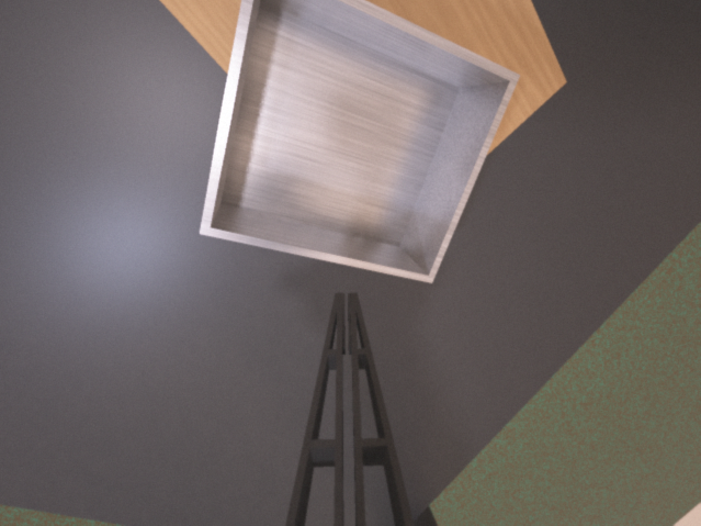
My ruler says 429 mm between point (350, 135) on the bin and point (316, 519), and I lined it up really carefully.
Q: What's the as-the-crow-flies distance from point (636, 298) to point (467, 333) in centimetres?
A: 172.5
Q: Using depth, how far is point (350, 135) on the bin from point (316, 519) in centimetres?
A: 42.9
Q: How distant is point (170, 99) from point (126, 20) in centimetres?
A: 4.4
